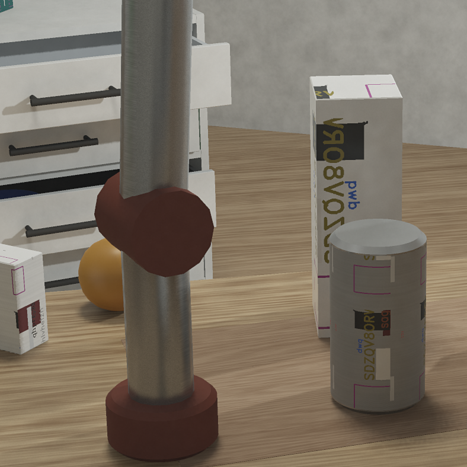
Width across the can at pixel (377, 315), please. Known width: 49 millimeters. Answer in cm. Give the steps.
Actual size ≈ 4.9 cm (given)
So the width is 4.9 cm.
